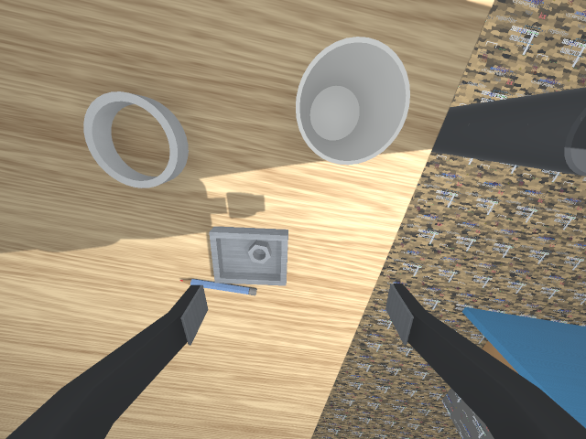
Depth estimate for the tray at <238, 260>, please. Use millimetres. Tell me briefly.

I'd estimate 295 mm.

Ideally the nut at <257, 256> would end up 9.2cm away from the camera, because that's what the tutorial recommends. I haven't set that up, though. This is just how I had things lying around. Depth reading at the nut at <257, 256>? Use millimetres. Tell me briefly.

285 mm.

